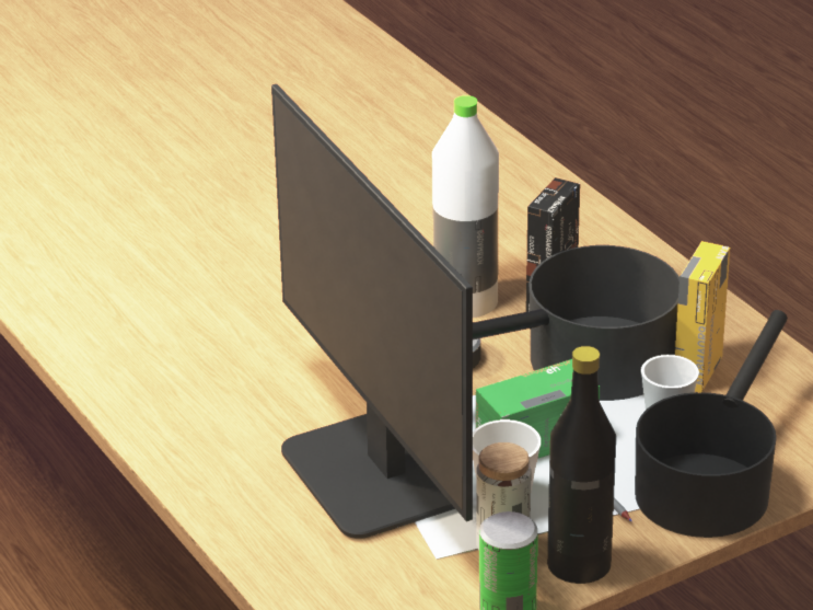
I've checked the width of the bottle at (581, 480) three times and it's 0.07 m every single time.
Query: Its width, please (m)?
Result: 0.07
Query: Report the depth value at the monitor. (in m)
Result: 2.68
